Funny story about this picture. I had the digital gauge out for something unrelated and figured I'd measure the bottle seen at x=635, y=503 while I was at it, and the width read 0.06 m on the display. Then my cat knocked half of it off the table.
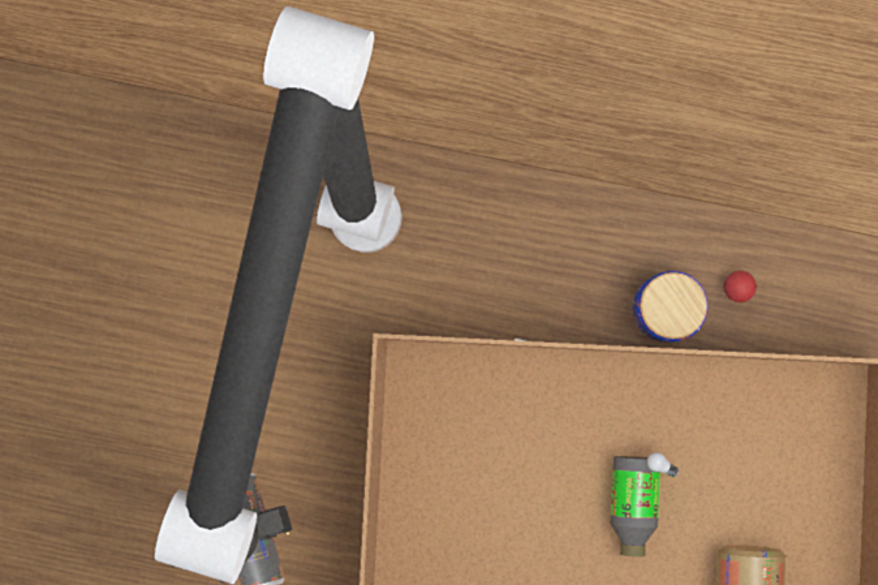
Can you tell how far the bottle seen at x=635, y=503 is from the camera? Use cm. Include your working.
True size = 6.0 cm (given)
Endpoints: (611, 505), (658, 507)
Size in pixels = sqrt((658 - 611)^2 + (507 - 505)^2) = 47 px
Focal length ≈ 1700 px
Distance = focal length * true size / size in pixels = 1700 * 6.0 / 47 = 217.0 cm
